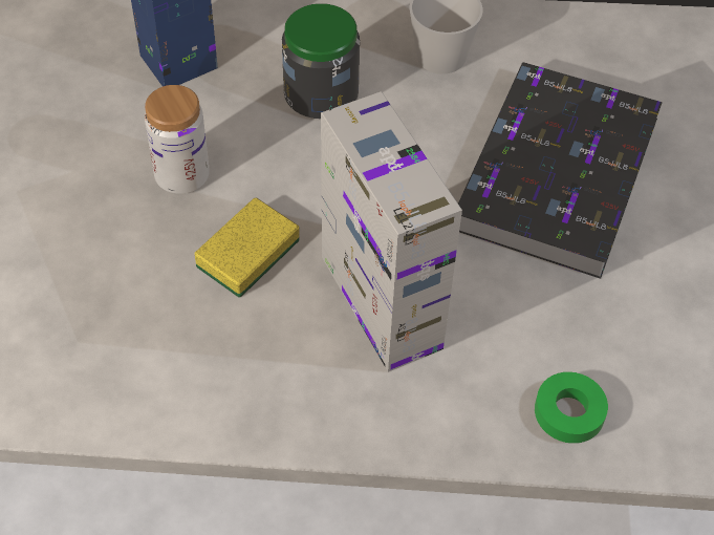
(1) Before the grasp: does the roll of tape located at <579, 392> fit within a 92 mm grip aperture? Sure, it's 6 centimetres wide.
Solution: Yes
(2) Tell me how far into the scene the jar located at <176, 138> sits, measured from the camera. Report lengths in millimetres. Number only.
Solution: 1203
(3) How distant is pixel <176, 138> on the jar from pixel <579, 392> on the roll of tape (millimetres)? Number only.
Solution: 435
